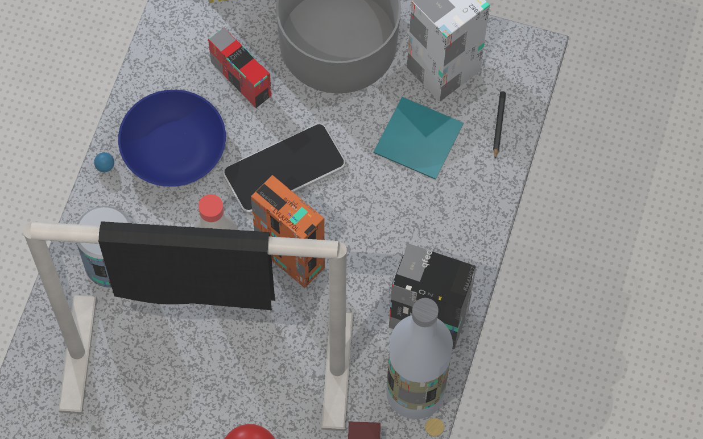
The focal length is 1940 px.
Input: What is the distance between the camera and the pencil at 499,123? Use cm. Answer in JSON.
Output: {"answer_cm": 266}
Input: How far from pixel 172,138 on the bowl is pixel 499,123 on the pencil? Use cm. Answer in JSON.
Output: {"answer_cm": 45}
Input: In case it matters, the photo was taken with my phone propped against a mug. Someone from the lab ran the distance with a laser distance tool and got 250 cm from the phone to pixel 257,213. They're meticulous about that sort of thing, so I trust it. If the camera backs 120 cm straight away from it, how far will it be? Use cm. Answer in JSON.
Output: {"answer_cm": 370}
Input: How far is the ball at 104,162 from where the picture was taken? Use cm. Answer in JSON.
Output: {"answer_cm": 264}
